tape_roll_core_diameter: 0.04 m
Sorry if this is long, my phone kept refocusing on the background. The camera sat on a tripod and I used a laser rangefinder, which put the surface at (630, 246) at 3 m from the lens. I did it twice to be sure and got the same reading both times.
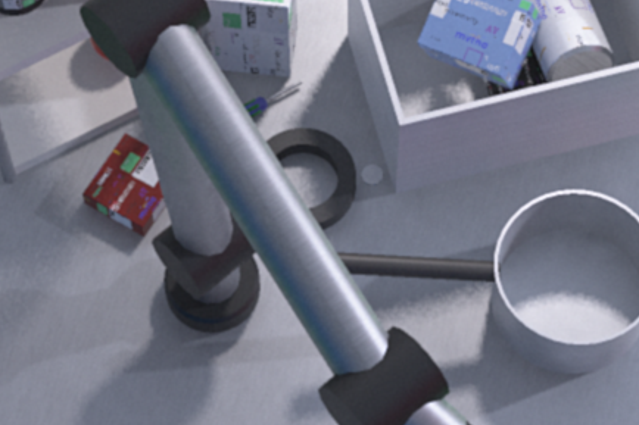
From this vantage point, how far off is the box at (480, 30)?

2.92 m

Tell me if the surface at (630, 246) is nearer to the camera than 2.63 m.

no

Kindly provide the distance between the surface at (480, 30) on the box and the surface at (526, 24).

0.06 m

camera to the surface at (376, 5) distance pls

3.1 m

